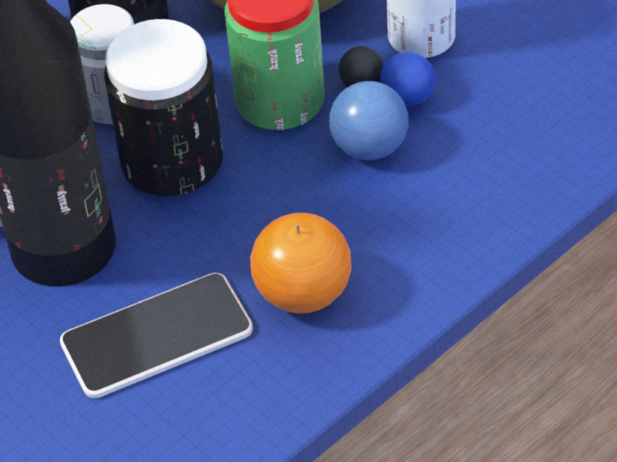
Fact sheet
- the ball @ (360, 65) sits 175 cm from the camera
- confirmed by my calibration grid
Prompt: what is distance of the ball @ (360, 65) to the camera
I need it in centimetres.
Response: 175 cm

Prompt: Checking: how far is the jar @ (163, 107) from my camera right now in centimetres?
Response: 162 cm

